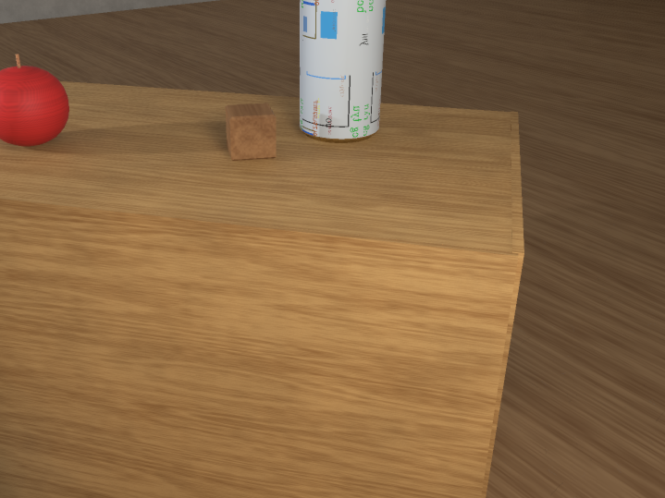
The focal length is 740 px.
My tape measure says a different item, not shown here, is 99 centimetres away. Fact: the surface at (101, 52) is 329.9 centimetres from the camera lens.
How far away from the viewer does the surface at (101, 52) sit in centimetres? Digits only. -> 329.9
